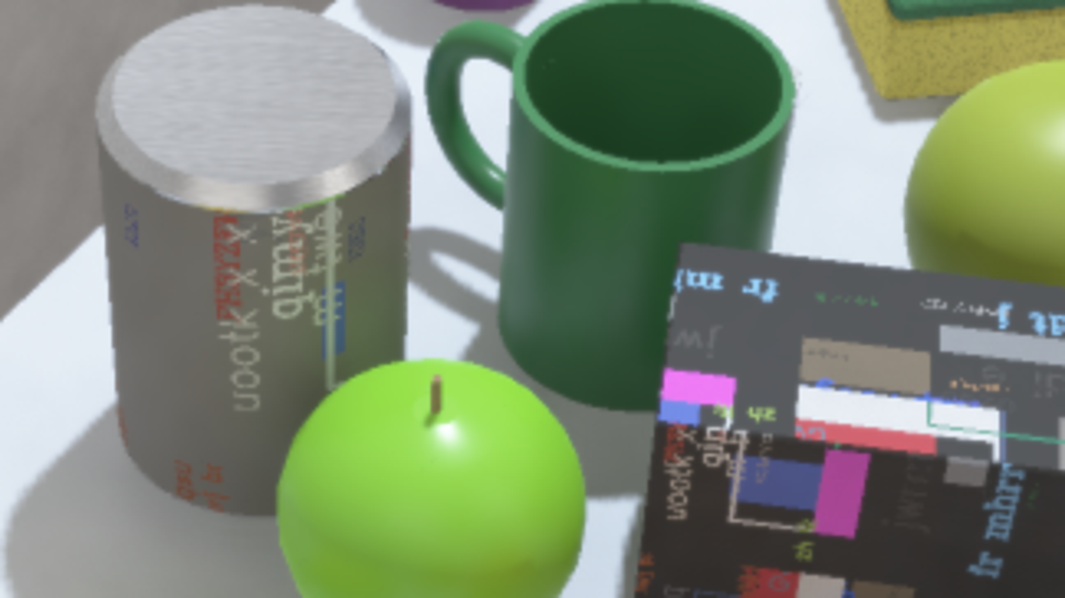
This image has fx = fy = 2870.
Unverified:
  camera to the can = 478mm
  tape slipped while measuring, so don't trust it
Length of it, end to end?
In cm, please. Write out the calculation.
Distance from the camera ≈ 70.0 cm
Endpoints: (254, 8), (254, 517)
Apparent size = 517 - 8 = 509 px
Actual size = distance from the camera × apparent size / focal length = 70.0 × 509 / 2870 = 12.4 cm
